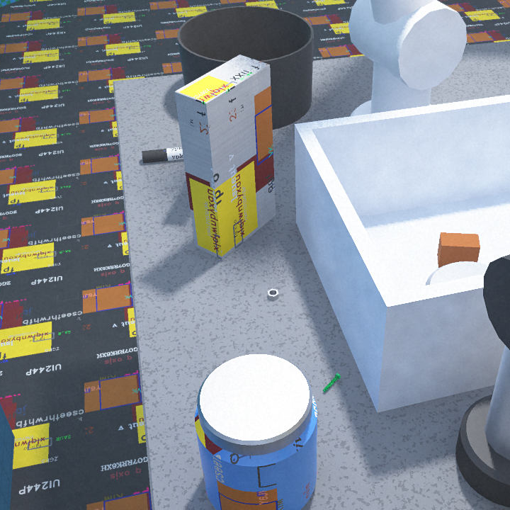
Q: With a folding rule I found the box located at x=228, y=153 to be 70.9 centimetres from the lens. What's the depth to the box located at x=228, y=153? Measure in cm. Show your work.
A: Distance = 70.9 cm (from the question)
Answer: 70.9 cm
